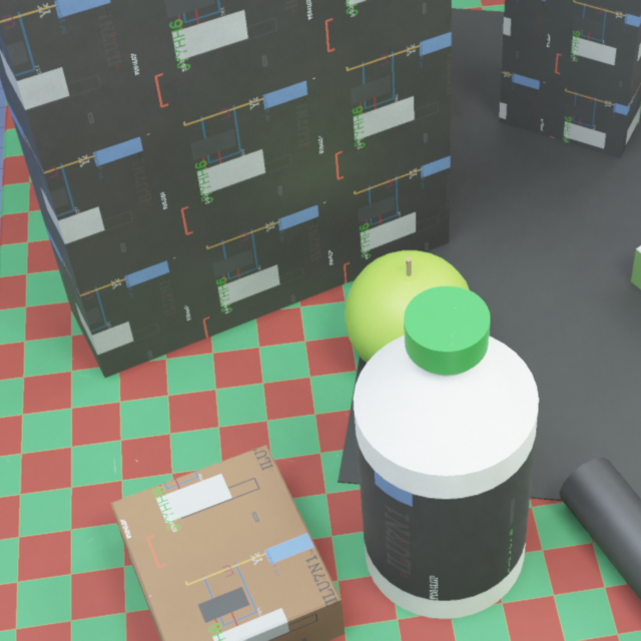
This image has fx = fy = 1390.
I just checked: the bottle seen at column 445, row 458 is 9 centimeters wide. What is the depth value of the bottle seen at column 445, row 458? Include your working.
True span = 9.0 cm, as given
Endpoints: (358, 452), (533, 452)
Apparent span = 533 − 358 = 175 px
Distance = focal length × true span ÷ apparent span = 1390 × 9.0 ÷ 175 = 71.5 cm
